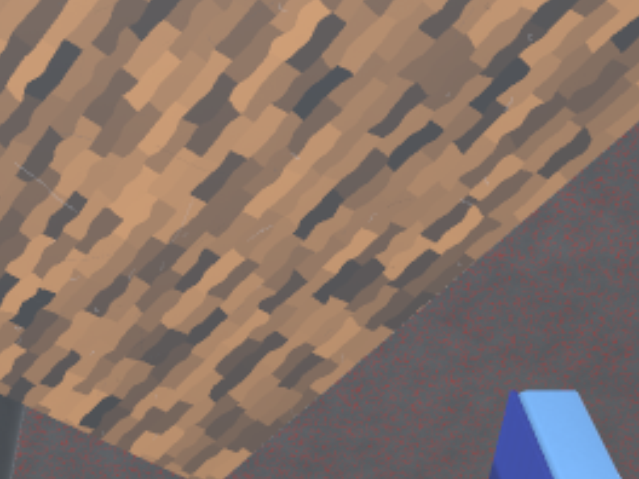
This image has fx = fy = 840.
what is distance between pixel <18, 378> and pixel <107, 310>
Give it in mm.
80
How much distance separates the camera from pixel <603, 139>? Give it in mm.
474
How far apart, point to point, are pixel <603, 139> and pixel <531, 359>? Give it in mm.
1191
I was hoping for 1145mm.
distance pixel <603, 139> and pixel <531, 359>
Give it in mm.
1191
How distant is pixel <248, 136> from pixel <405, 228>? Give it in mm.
112
